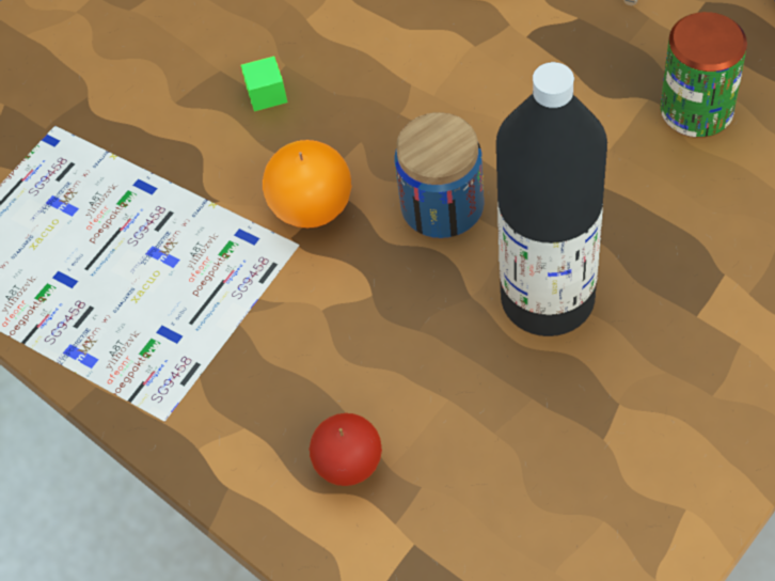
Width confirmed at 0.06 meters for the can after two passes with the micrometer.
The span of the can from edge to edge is 0.06 meters.
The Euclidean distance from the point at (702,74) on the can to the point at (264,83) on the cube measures 0.37 meters.
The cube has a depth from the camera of 1.17 meters.
